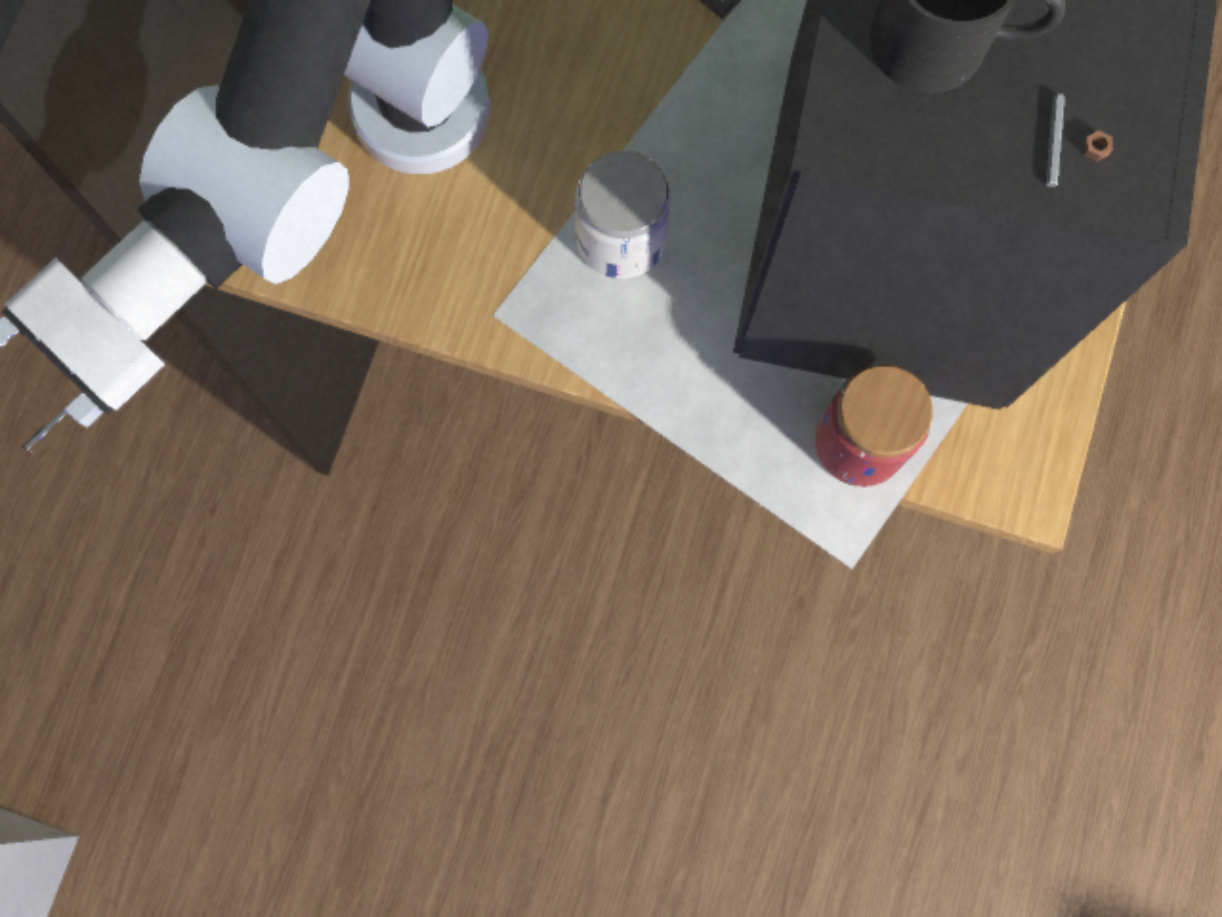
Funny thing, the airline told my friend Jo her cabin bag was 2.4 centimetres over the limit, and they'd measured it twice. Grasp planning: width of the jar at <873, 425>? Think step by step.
Distance ≈ 117.7 cm
Edges: (839, 391), (906, 459)
Size in the image = √((906 − 839)² + (459 − 391)²) = 95 px
Focal length ≈ 1400 px
True size = distance × size in the image / focal length = 117.7 × 95 / 1400 = 8.0 cm
